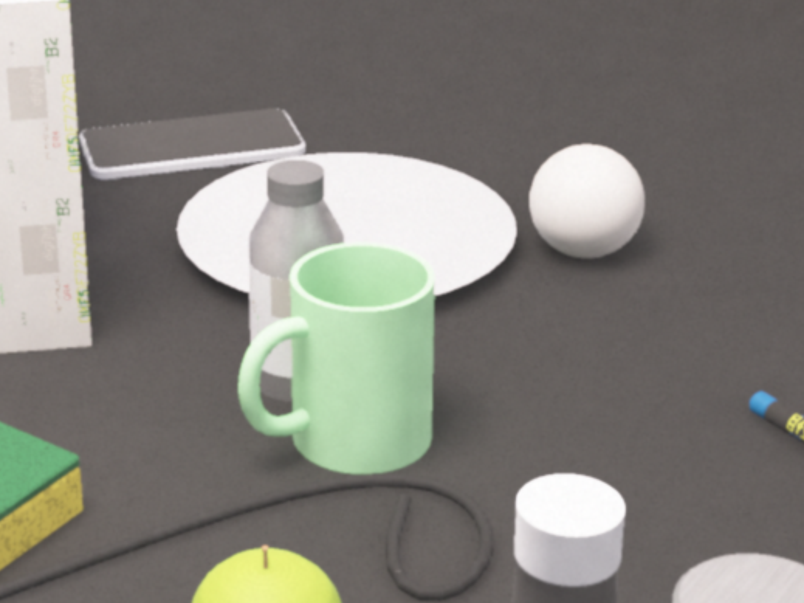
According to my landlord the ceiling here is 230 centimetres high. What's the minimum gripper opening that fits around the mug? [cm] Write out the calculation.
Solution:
Distance: about 96.8 cm
Edge pixels: (246, 356), (431, 360)
Apparent span = sqrt((431 - 246)^2 + (360 - 356)^2) = 185 px
Focal length: about 1990 px
True span = distance * apparent span / focal length = 96.8 * 185 / 1990 = 9.0 cm
